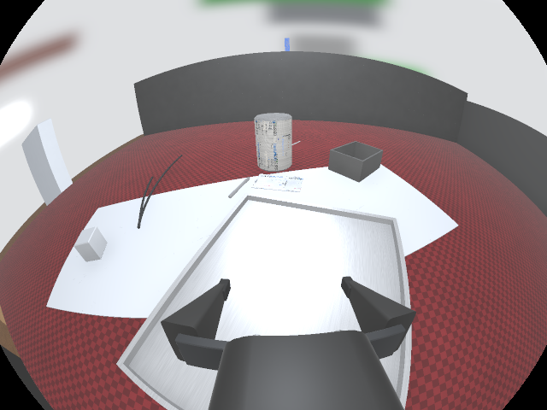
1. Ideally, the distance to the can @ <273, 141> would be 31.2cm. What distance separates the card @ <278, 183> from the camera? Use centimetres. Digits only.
34.1
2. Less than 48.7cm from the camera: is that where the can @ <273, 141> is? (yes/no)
Yes.
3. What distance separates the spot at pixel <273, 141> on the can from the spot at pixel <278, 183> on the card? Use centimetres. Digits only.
8
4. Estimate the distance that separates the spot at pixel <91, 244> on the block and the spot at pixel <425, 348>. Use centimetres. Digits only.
40.9
